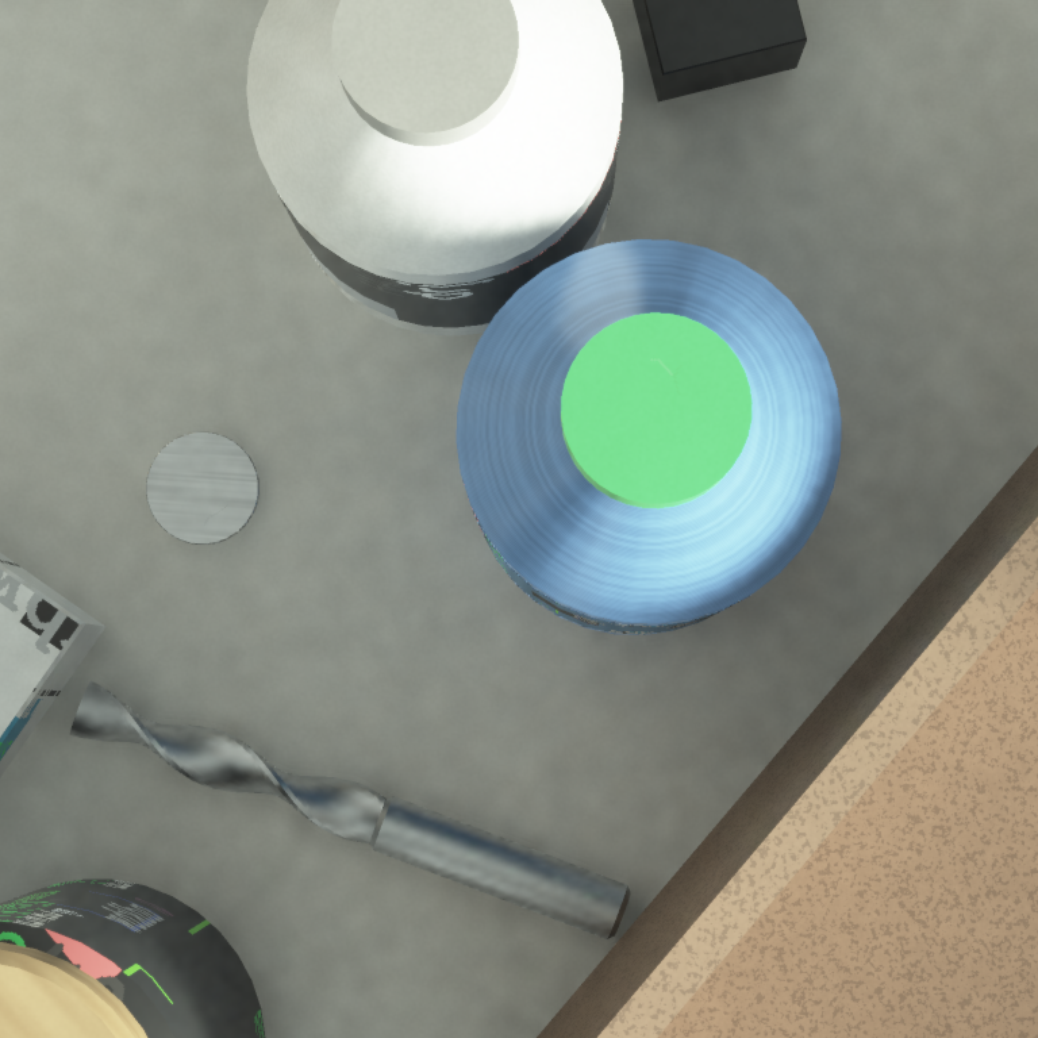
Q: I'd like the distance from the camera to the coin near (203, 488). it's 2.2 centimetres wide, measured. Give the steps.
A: Actual size ≈ 2.2 cm (from the question)
Endpoints: (146, 487), (258, 487)
Size in pixels = 258 - 146 = 112 px
Focal length ≈ 3250 px
Distance = focal length * actual size / size in pixels = 3250 * 2.2 / 112 = 63.8 cm
